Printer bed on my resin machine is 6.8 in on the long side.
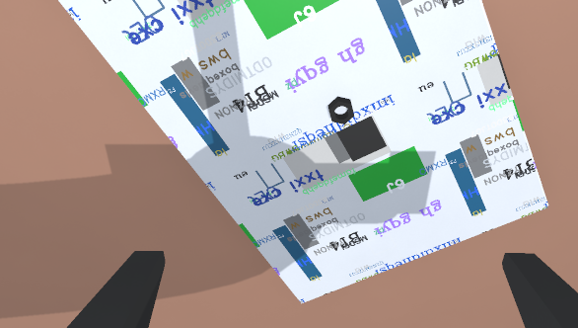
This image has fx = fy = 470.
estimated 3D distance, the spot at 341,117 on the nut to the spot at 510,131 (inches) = 3
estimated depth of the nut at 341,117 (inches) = 7.8
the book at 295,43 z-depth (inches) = 7.2
